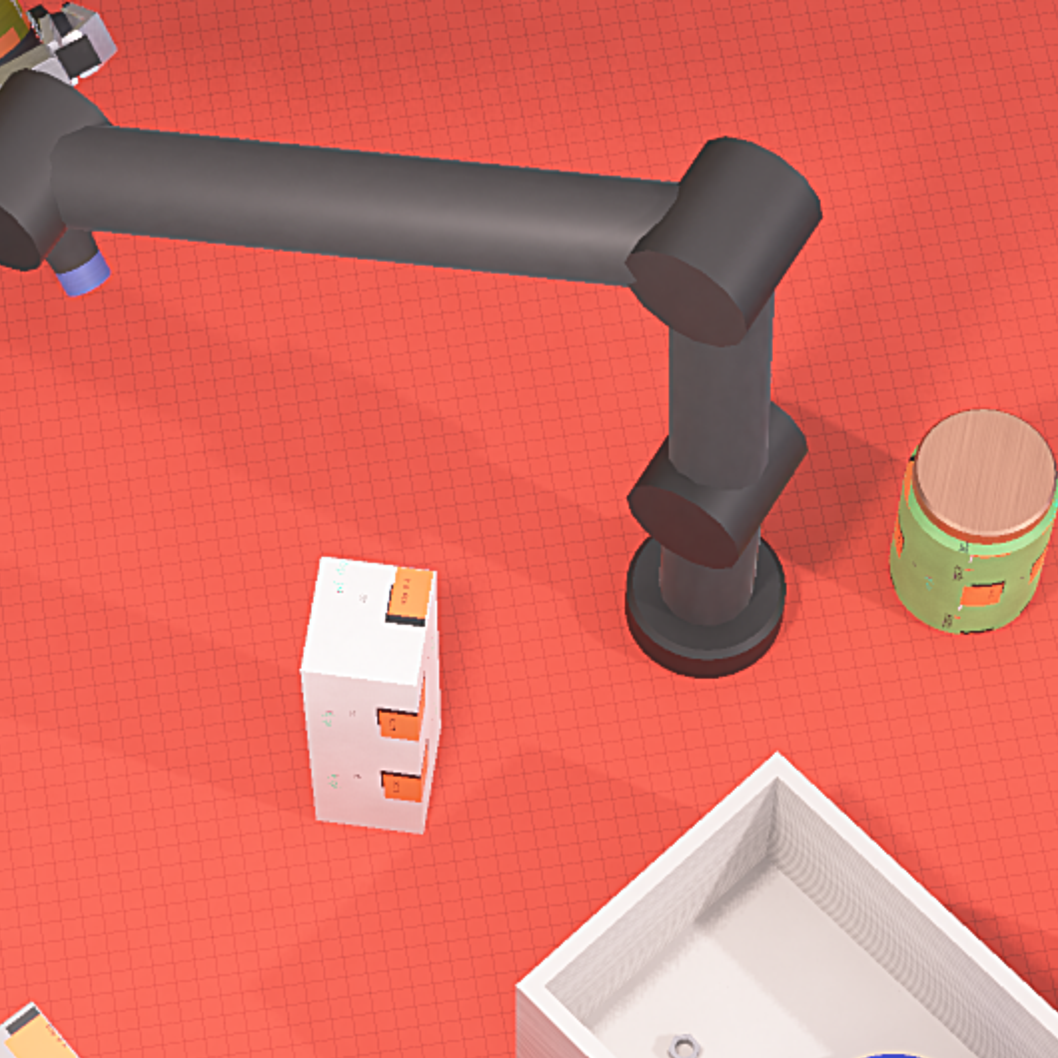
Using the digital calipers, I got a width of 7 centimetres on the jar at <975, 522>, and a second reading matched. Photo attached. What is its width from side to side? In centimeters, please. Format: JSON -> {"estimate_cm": 7}
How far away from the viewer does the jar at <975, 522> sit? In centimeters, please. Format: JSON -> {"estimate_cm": 190}
